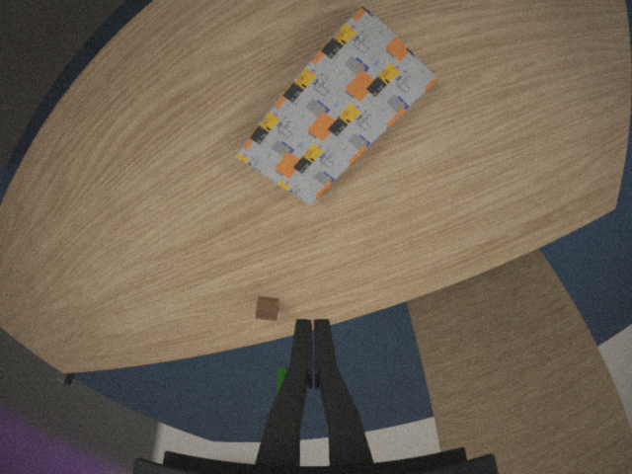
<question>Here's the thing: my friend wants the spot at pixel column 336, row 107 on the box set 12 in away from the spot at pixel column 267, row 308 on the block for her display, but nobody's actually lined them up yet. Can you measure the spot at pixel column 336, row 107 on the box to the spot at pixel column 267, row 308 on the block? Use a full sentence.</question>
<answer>Going straight from the spot at pixel column 336, row 107 on the box to the spot at pixel column 267, row 308 on the block covers 12.6 in.</answer>
